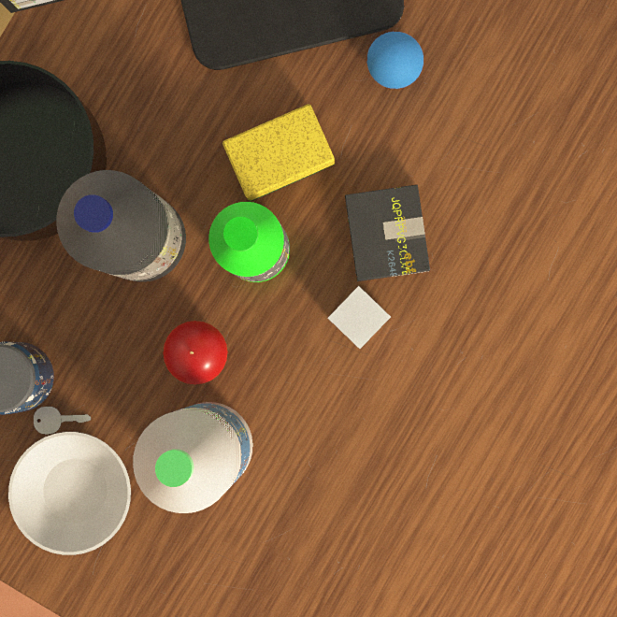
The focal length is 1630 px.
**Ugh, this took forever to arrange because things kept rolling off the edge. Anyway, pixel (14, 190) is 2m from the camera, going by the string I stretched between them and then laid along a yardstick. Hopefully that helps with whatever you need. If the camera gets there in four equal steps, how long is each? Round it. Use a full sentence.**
It works out to 0.5m.

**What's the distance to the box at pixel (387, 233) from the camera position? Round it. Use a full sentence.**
The box at pixel (387, 233) is at a depth of 2m.

